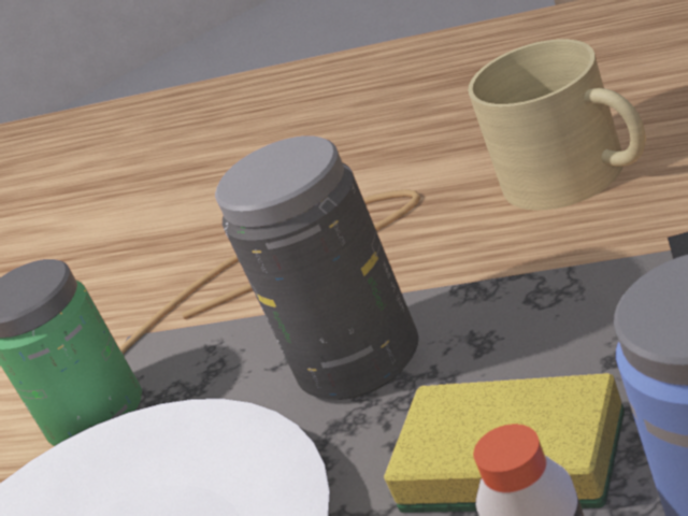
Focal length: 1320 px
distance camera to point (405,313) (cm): 81
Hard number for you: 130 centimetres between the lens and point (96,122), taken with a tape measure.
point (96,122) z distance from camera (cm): 130
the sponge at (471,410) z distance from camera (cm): 69.5
